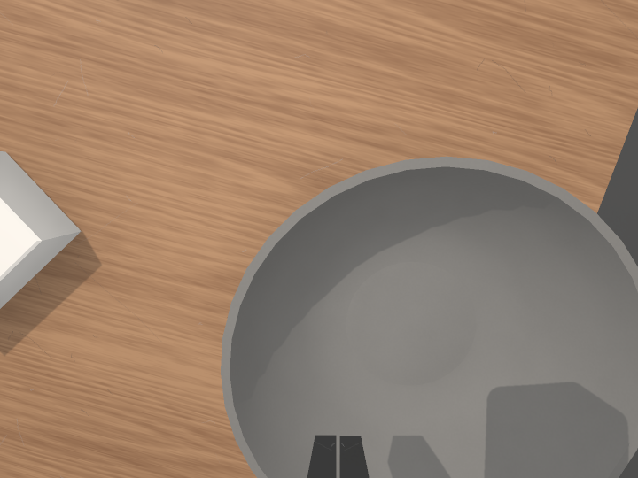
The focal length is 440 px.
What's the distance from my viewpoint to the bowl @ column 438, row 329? Estimated at 187 mm.
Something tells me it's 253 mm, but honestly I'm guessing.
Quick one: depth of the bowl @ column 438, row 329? About 187 mm.
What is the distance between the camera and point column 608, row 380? 152 mm from the camera.
